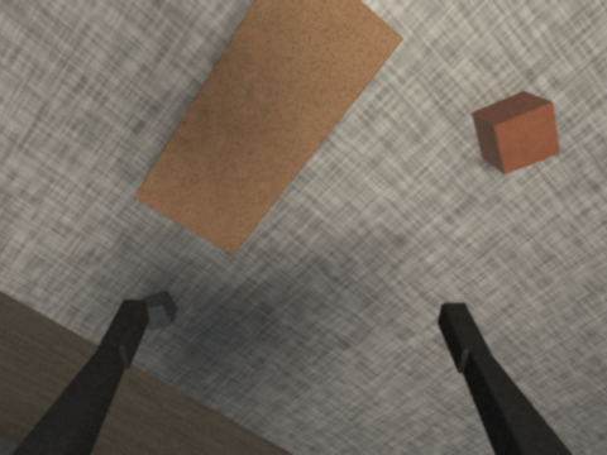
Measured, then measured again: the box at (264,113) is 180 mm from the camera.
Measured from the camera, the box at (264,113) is 180 mm away.
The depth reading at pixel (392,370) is 338 mm.
